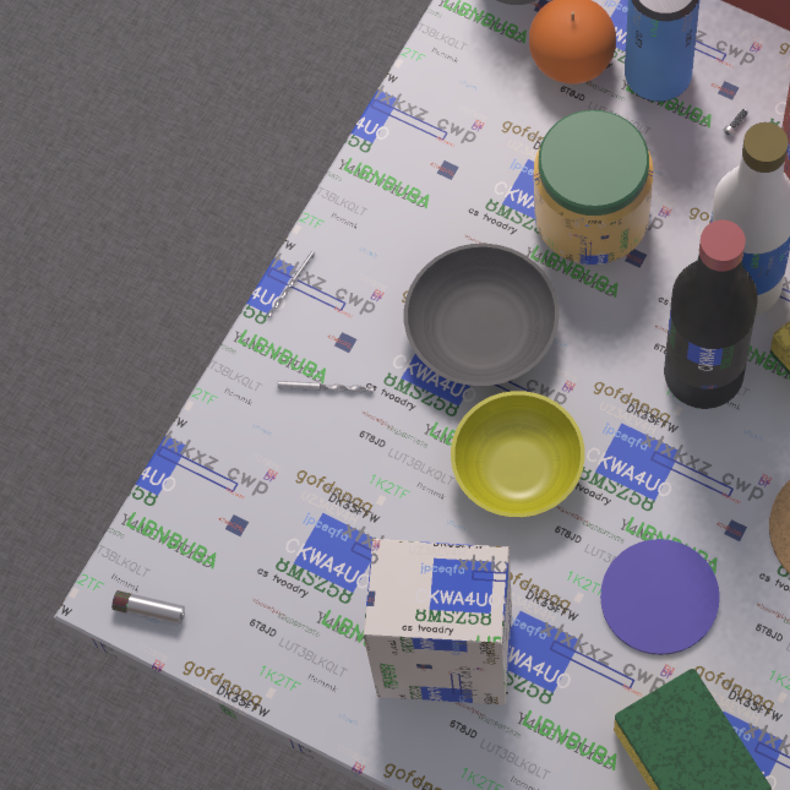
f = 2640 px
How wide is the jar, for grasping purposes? I'd put it at 0.09m.
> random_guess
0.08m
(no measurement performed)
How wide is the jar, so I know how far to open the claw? The jar: about 0.09m.
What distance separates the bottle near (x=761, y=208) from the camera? 1.83m or so.
